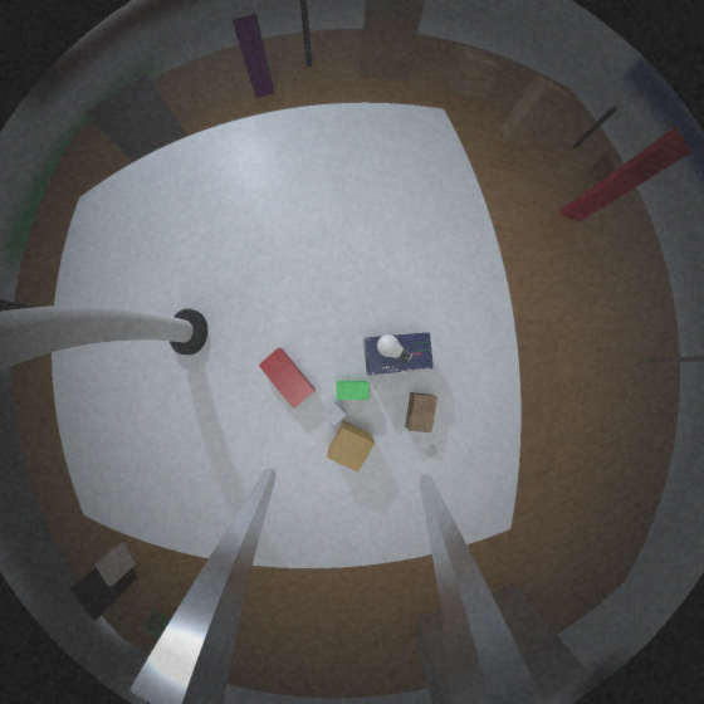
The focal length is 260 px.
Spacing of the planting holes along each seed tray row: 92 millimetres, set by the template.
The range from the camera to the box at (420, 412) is 413 millimetres.
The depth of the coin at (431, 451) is 442 millimetres.
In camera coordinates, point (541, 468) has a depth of 1278 millimetres.
